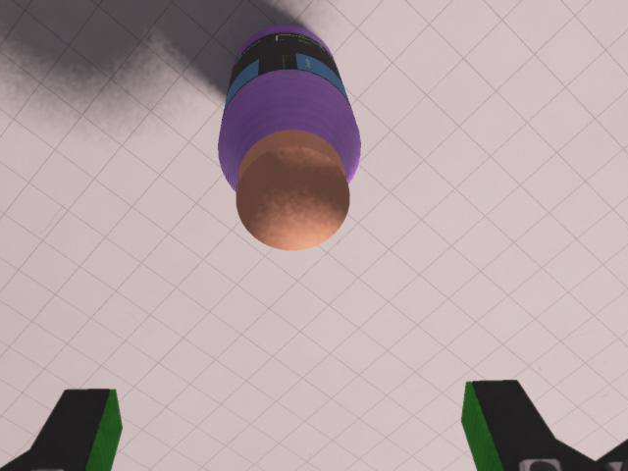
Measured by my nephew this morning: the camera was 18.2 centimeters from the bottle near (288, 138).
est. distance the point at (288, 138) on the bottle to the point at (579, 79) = 17.3 centimeters.
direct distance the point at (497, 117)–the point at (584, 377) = 15.6 centimeters.
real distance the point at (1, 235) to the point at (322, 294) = 15.4 centimeters.
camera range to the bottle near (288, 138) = 18.2 centimeters.
